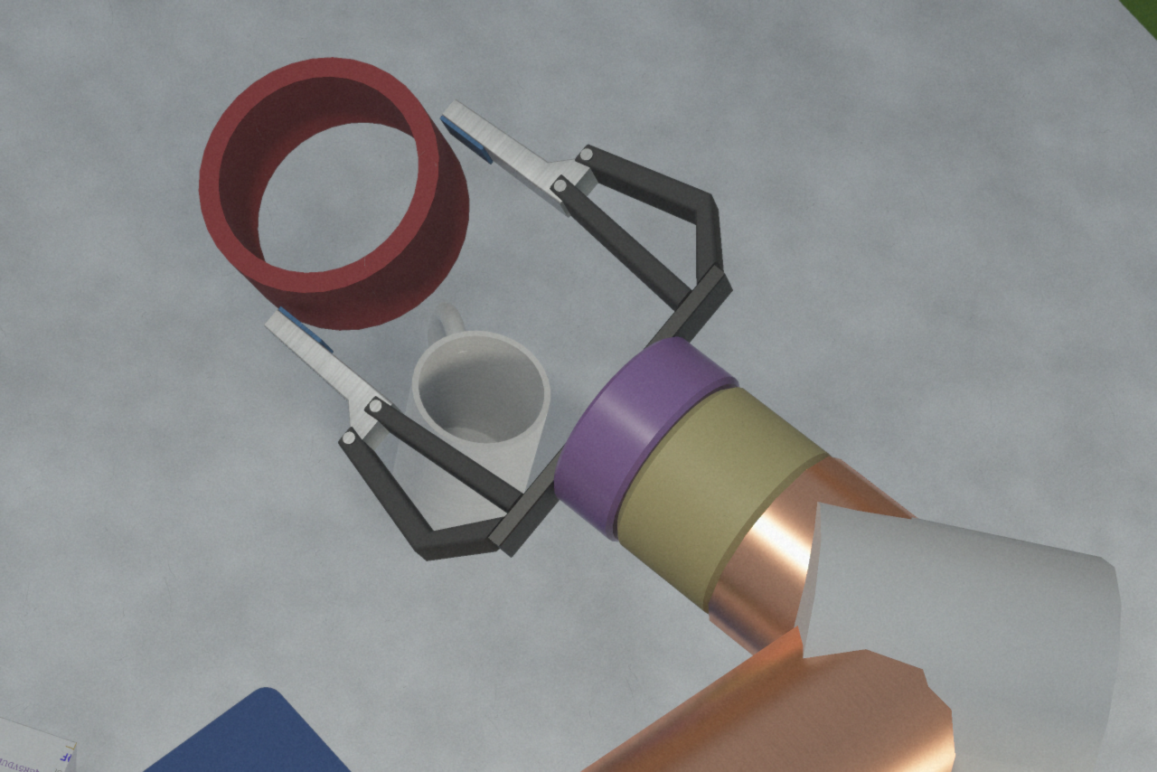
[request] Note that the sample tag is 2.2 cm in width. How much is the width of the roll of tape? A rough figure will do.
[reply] 9 cm
